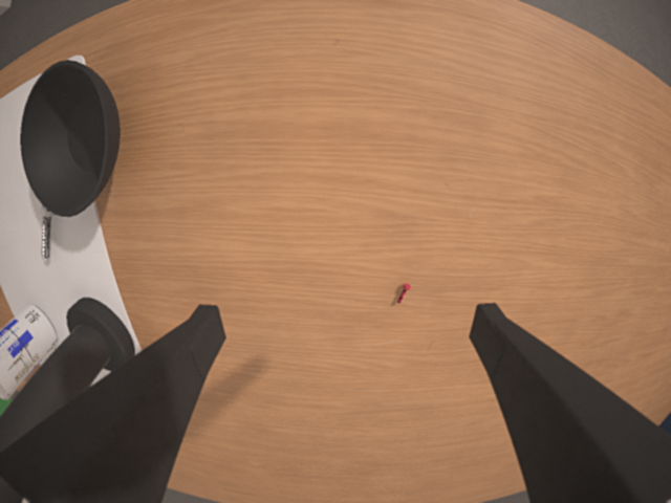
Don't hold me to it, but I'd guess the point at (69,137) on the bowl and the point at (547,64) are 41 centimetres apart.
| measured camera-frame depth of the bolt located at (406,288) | 21.5 centimetres |
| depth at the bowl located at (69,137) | 16.5 centimetres |
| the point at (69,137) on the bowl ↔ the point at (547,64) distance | 37.4 centimetres |
